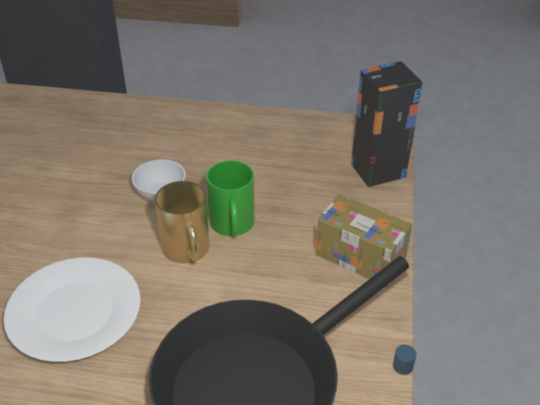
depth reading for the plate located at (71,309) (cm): 103.1
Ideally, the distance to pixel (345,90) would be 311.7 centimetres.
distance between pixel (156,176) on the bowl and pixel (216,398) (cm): 46.1
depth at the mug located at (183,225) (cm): 105.3
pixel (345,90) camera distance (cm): 319.2
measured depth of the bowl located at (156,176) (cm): 124.6
